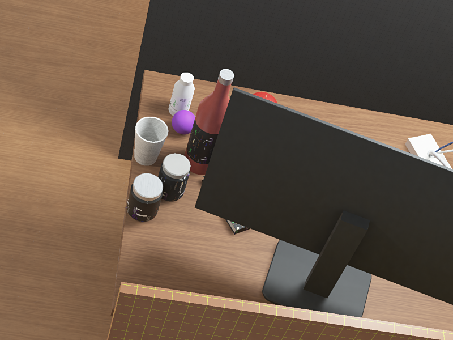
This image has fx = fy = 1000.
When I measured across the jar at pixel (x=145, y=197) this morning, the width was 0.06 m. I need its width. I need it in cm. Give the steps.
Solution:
Real span = 6.0 cm (given)
There's nothing to calculate: the width is 6.0 cm.
